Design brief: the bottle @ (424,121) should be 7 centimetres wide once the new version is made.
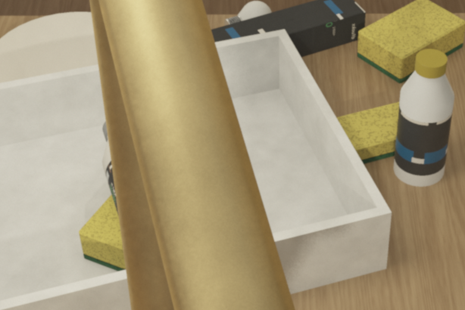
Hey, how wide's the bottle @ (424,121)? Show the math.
Depth ~ 100.8 cm
Edges: (398, 115), (450, 120)
Span in pixels = sqrt((450 - 398)**2 + (120 - 115)**2) = 52 px
Focal length ~ 1030 px
Actual span = depth * span in pixels / focal length = 100.8 * 52 / 1030 = 5.1 cm
